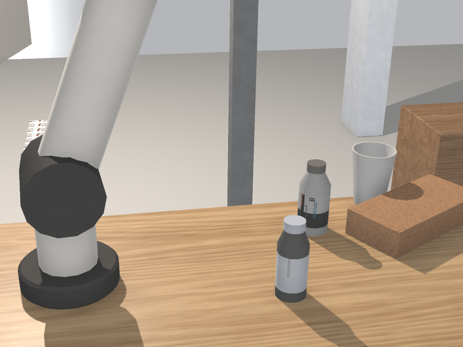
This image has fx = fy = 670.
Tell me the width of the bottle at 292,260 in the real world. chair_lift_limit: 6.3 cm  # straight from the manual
4.2 cm
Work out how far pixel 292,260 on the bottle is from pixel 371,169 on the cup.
32.2 cm
